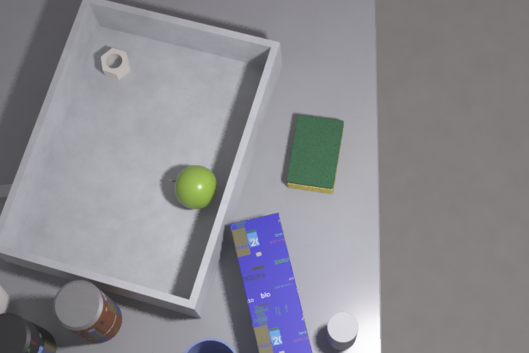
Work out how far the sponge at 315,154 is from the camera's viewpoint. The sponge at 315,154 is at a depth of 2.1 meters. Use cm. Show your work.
Distance ≈ 210.0 cm (given)
No estimate is needed, so the answer is 210.0 cm.
